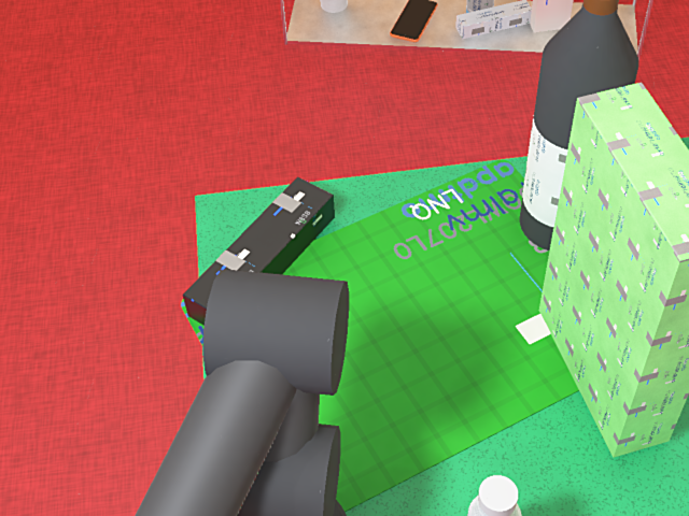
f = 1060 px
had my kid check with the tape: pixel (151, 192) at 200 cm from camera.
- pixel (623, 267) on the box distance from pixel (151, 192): 139.5 cm
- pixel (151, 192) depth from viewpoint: 200 cm
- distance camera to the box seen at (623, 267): 72.7 cm
